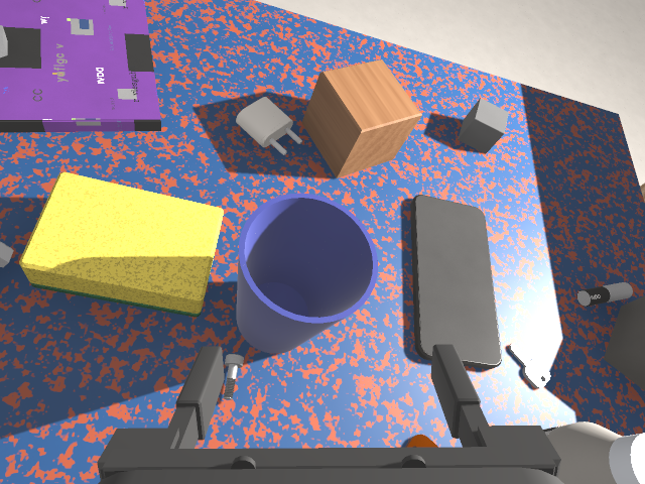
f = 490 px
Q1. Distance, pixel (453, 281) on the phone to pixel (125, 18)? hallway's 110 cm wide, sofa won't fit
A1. 34.6 cm

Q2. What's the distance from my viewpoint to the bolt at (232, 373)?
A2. 30.5 cm

